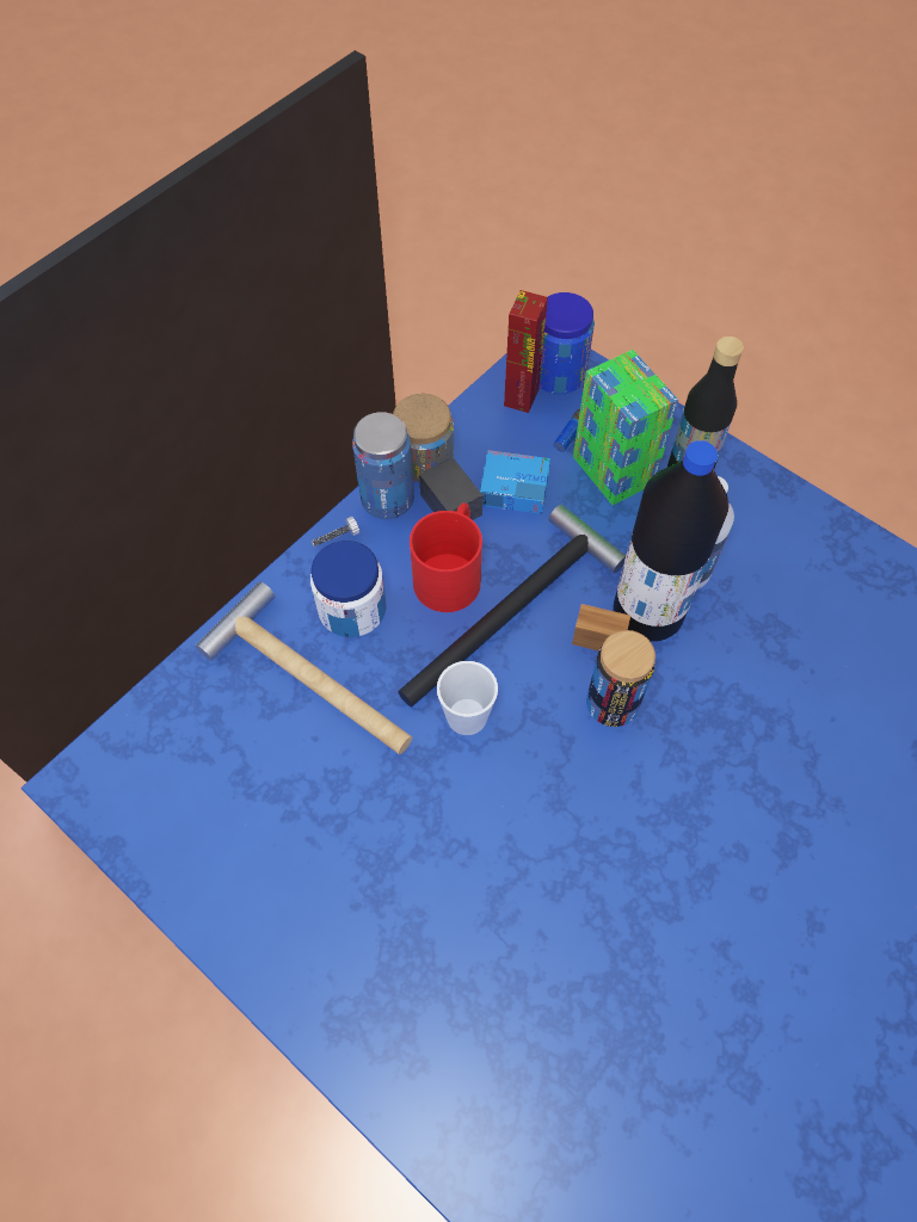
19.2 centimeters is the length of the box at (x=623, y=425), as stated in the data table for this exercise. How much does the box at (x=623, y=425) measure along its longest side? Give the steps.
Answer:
Physical size = 19.2 cm (given)
There's nothing to calculate: the length is 19.2 cm.
